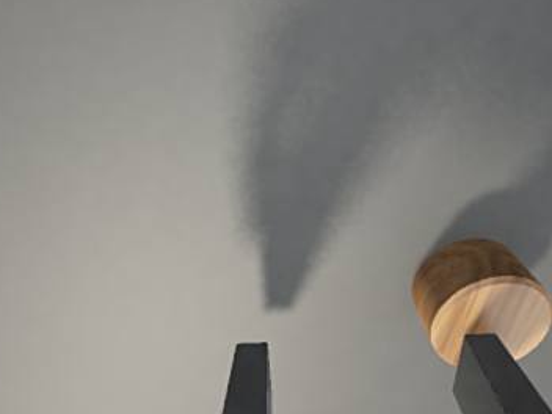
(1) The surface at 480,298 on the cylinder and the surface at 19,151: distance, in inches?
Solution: 5 in
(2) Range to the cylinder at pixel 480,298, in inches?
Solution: The cylinder at pixel 480,298 sits about 4 in away.
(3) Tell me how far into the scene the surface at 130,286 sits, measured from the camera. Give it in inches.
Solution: Looks like 5 in.
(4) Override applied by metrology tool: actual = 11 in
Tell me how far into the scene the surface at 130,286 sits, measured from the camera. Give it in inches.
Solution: Depth: 11 in.
